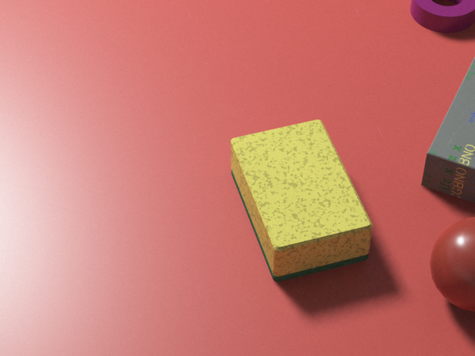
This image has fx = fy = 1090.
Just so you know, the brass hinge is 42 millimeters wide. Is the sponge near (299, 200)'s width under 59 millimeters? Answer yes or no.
no
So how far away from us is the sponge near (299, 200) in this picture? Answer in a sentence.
That's 789 millimeters.
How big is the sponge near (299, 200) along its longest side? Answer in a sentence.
It comes to about 118 millimeters.
